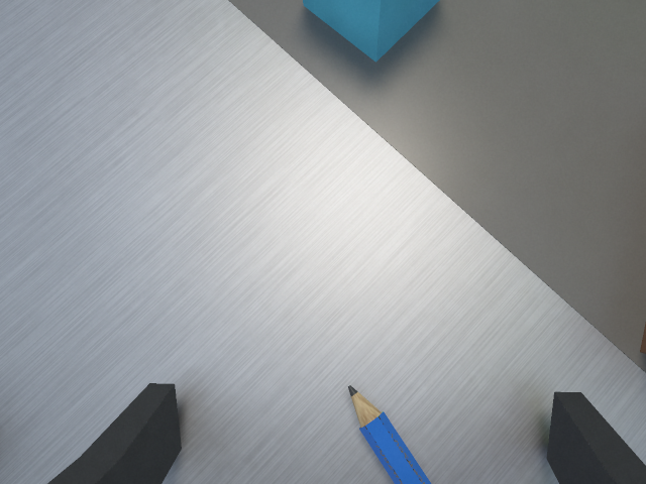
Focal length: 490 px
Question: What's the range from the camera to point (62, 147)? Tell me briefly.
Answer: Around 166 mm.

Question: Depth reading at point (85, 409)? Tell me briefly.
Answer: Somewhere near 144 mm.

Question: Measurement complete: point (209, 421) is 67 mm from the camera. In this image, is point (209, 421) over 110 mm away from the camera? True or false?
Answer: False

